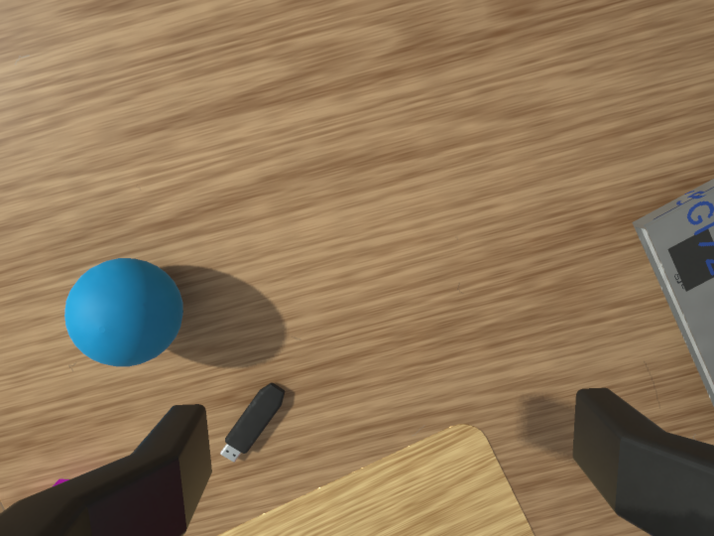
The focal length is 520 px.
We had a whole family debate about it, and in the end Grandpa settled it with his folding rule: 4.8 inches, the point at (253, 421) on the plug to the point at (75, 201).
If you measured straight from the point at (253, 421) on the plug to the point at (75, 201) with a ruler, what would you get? I get 4.8 inches.
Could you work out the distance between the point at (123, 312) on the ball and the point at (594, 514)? 9.4 inches
